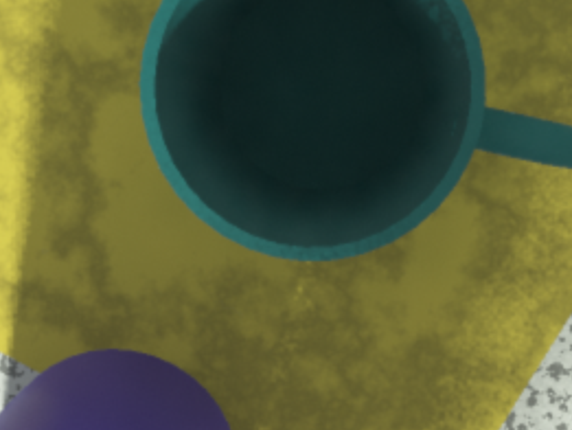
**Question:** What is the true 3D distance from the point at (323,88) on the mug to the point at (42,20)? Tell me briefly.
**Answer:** Just about 9.2 centimeters.

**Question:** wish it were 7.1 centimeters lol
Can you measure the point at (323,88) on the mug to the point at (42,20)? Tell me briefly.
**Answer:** Somewhere around 9.2 centimeters.

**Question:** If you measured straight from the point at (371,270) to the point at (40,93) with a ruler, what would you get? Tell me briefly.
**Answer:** They're about 12.2 centimeters apart.

